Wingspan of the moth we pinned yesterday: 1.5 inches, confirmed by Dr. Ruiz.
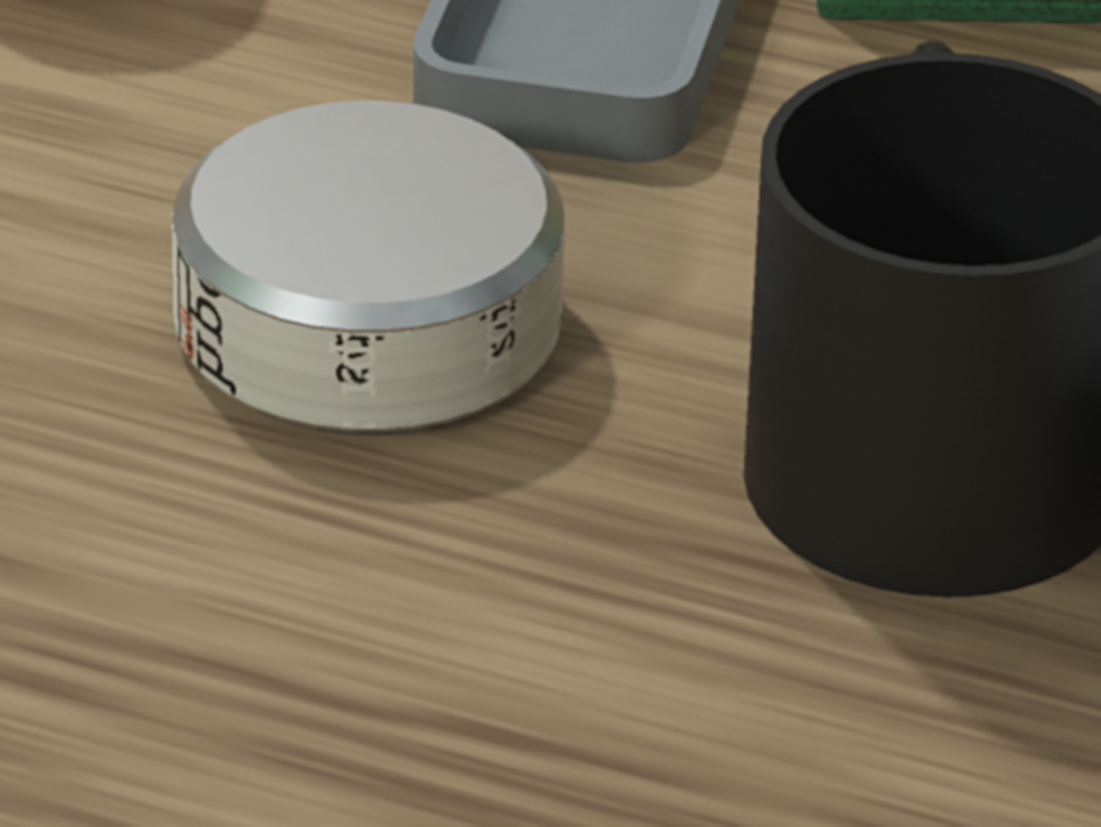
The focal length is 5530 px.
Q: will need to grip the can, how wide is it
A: 3.3 inches.
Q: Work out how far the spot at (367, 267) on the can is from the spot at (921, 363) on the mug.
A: 5.2 inches.
